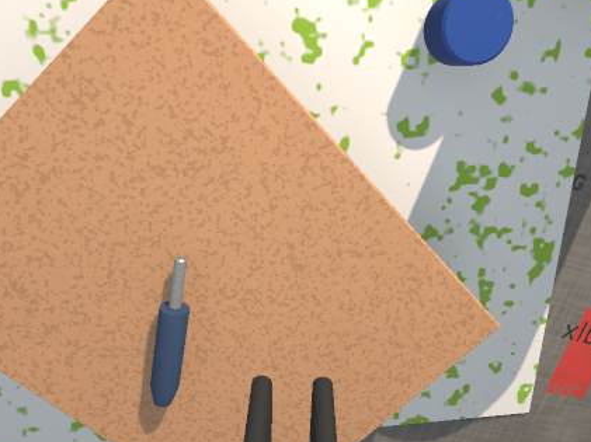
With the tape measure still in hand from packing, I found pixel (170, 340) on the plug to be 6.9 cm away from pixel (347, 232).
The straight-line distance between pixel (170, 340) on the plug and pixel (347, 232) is 6.9 cm.
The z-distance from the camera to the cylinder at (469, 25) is 17.3 cm.
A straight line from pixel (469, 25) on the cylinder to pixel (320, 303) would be 11.6 cm long.
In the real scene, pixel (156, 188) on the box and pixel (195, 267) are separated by 2.9 cm, point to point.
